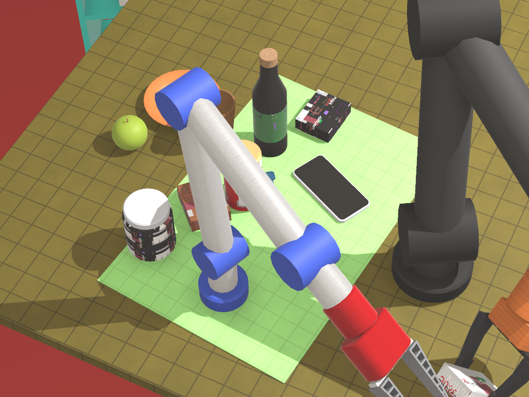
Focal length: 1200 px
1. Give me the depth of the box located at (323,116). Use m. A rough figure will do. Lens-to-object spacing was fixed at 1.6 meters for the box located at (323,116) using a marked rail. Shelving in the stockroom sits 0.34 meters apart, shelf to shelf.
1.6 meters.
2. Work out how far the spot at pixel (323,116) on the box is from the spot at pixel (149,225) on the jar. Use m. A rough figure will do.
0.3 meters.
